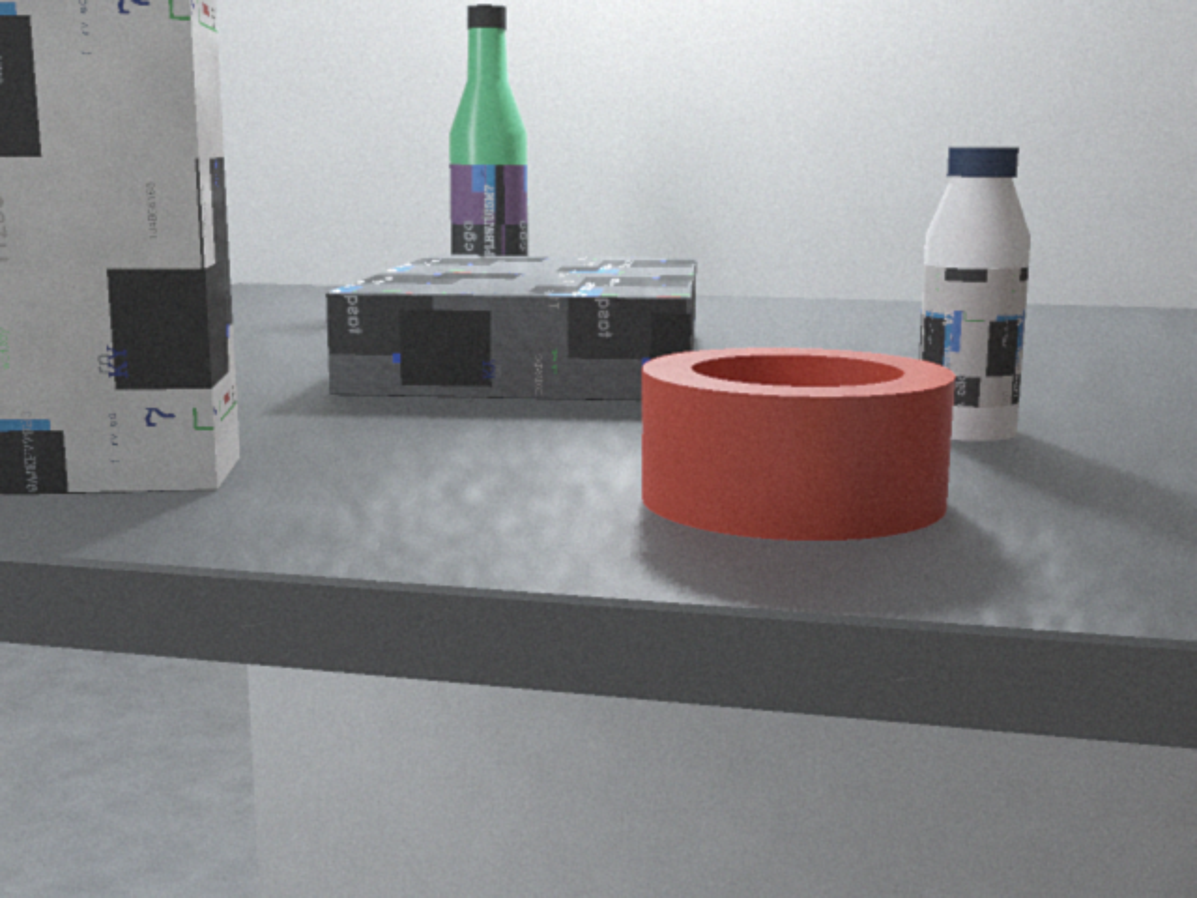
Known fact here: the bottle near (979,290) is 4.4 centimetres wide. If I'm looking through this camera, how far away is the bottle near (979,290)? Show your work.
Real size = 4.4 cm (your figure)
Opposite edges: (922, 289), (1025, 295)
Size in pixels = √((1025 - 922)² + (295 - 289)²) = 103 px
Focal length ≈ 1360 px
Distance = focal length · real size / size in pixels = 1360 · 4.4 / 103 = 58.1 cm
